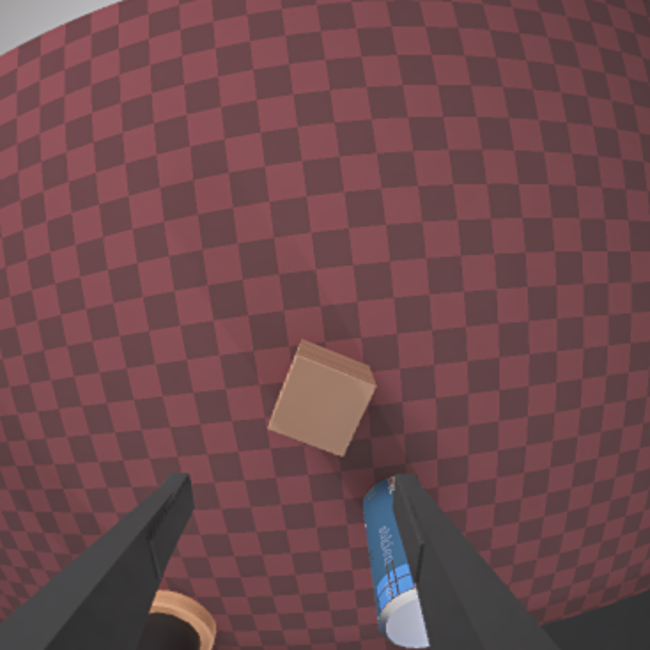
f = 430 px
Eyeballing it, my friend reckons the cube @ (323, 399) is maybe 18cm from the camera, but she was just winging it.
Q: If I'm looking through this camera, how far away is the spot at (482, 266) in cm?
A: 29.5cm.
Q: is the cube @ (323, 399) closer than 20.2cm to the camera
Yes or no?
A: No.
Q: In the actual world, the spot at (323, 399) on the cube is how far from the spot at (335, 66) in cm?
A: 23.2cm.
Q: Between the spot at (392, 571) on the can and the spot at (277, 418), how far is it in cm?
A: 11.5cm.
